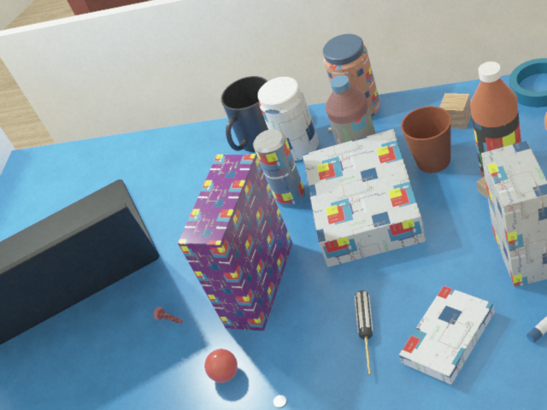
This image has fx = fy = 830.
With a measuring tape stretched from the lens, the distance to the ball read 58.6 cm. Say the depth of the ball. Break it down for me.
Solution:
Distance from the camera = 58.6 cm (given)
There's nothing to calculate: the depth is 58.6 cm.
